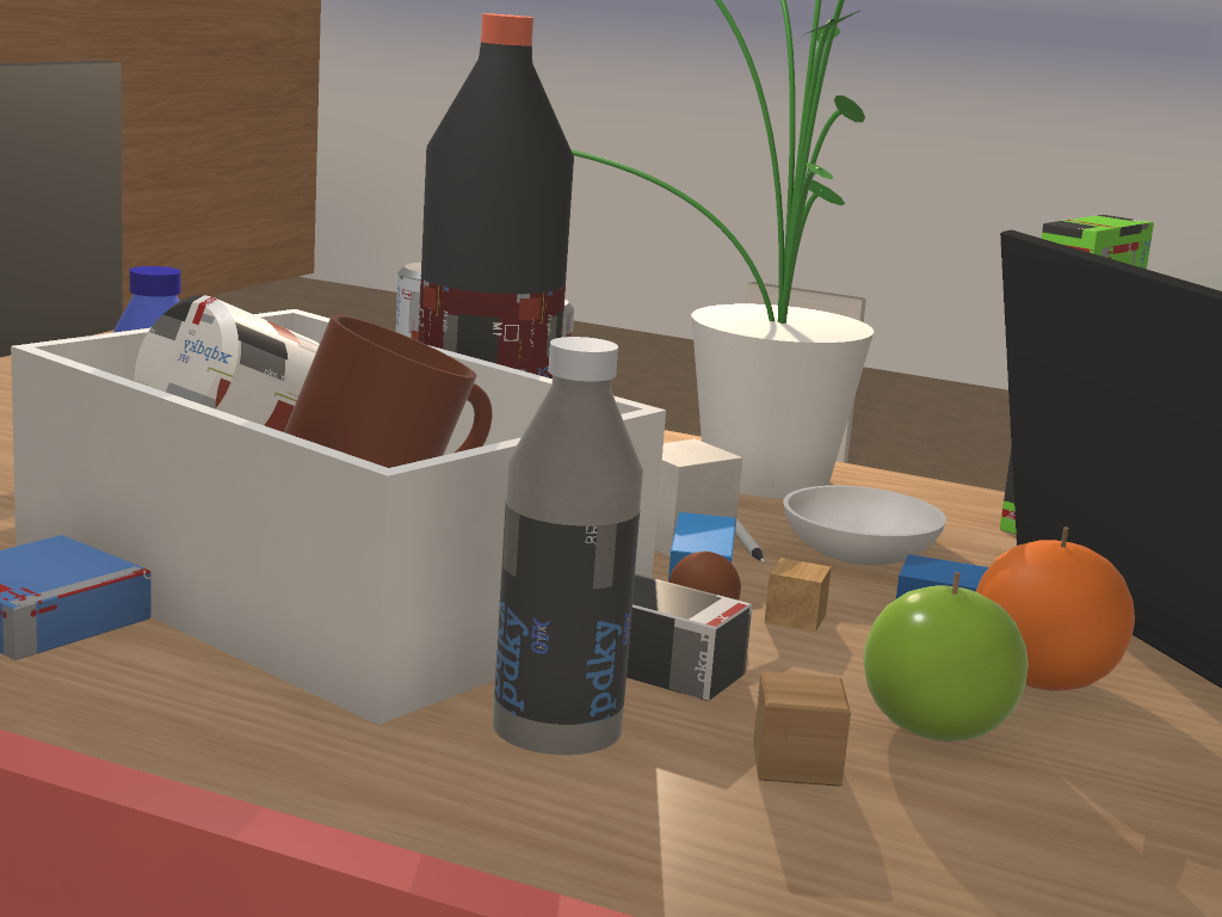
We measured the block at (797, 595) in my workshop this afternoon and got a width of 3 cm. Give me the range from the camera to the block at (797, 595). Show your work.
Physical span = 3.0 cm, as given
Endpoints: (768, 590), (827, 599)
Span in pixels = sqrt((827 - 768)^2 + (599 - 590)^2) = 60 px
Focal length: about 1710 px
Depth = focal length * physical span / span in pixels = 1710 * 3.0 / 60 = 85.5 cm
